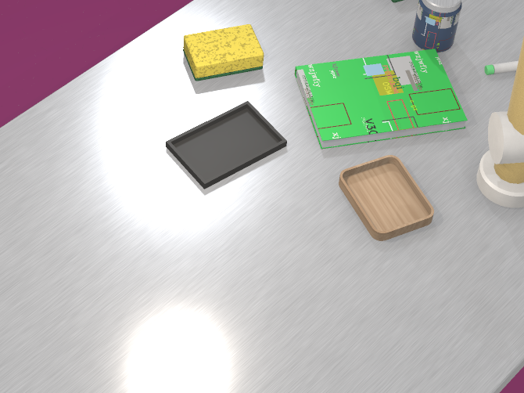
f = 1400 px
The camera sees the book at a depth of 2.2m.
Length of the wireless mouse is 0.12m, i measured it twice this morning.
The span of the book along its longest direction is 0.24m.
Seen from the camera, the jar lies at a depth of 2.25m.
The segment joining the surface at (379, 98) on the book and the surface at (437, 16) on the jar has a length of 0.17m.
